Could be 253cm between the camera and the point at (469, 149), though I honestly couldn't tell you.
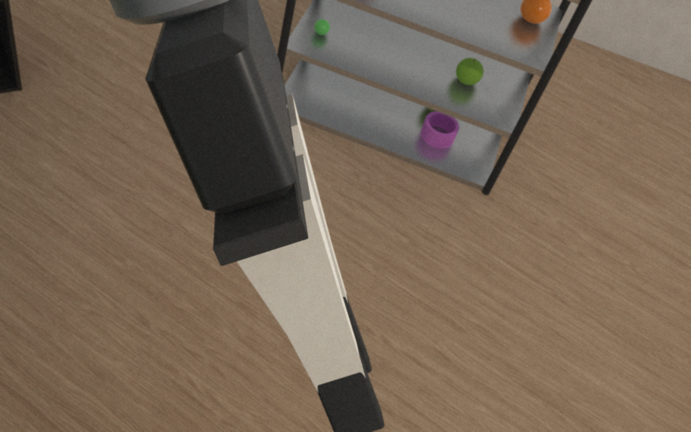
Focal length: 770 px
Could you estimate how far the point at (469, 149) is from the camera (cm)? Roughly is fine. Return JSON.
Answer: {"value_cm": 214}
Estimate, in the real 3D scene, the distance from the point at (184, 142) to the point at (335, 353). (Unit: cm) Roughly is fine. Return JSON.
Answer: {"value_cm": 10}
